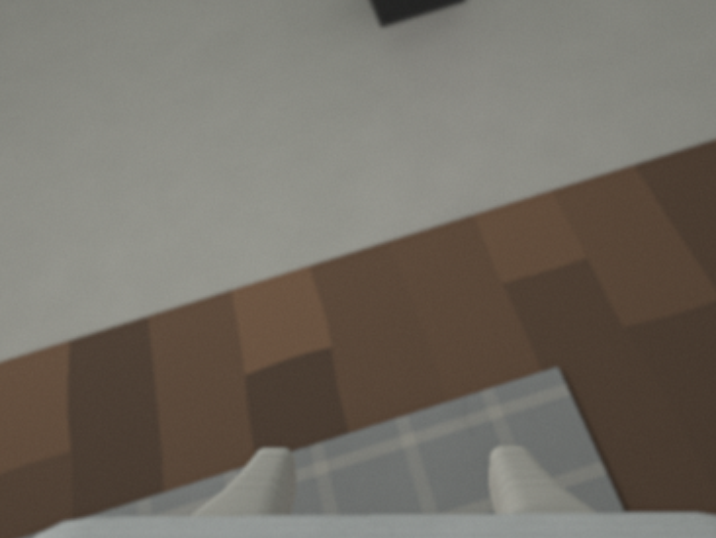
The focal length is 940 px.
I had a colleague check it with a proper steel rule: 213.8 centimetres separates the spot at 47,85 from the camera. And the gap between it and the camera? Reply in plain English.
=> It's 213.8 centimetres.
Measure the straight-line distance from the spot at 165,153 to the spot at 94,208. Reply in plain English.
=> I get 17.8 centimetres.
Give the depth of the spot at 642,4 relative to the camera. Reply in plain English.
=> It's 187.8 centimetres away.
